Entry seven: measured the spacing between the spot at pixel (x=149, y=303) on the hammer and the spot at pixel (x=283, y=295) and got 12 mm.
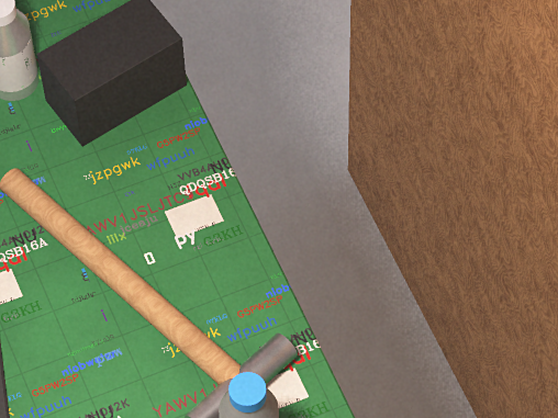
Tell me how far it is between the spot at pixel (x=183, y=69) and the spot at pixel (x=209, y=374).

31 centimetres.

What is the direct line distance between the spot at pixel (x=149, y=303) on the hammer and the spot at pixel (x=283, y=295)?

Roughly 12 centimetres. The 12 mm figure must have the wrong number or unit.

